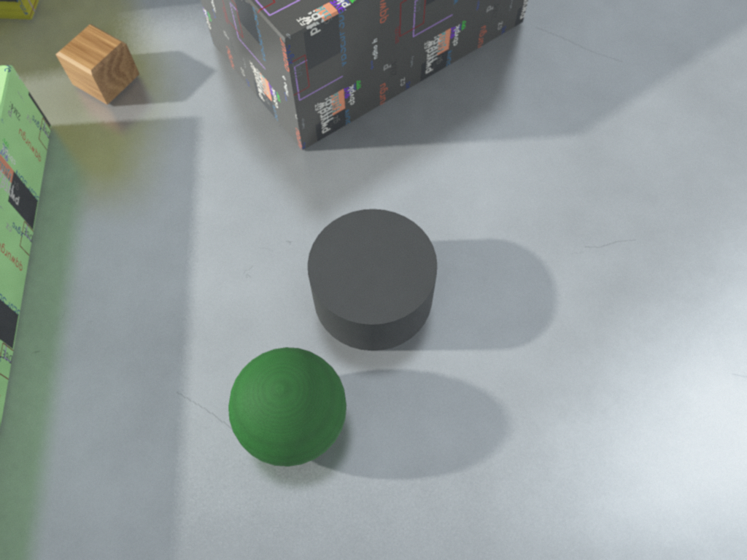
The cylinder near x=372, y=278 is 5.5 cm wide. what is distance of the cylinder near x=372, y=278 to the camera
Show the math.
True size = 5.5 cm (as stated)
Edge pixels: (311, 292), (437, 266)
Size in pixels = √((437 - 311)² + (292 - 266)²) = 129 px
Focal length ≈ 710 px
Distance from the camera = focal length · true size / size in pixels = 710 · 5.5 / 129 = 30.3 cm
